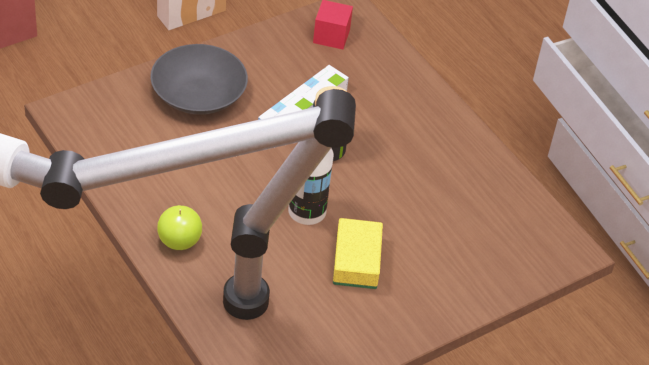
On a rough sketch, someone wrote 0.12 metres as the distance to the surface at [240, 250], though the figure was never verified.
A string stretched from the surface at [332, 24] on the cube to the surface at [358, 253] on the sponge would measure 0.52 metres.
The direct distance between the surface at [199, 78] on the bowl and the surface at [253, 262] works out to 0.53 metres.
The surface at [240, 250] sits 2.21 metres from the camera.
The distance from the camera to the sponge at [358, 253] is 2.39 metres.
